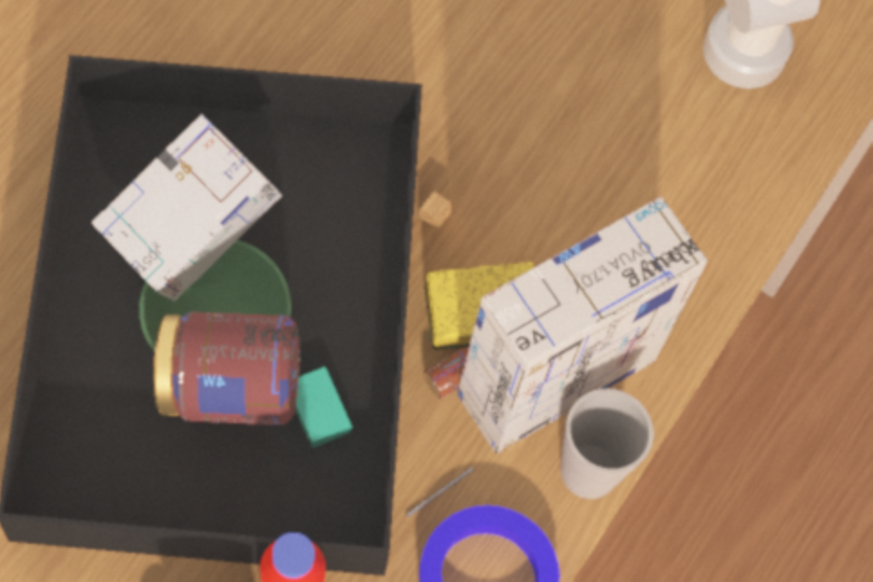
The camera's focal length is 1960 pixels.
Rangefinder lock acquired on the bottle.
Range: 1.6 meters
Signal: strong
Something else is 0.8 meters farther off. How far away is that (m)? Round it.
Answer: 2.4 meters.
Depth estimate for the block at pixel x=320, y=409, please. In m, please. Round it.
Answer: About 1.8 meters.
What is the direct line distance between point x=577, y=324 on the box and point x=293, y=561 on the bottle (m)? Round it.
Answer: About 0.3 meters.
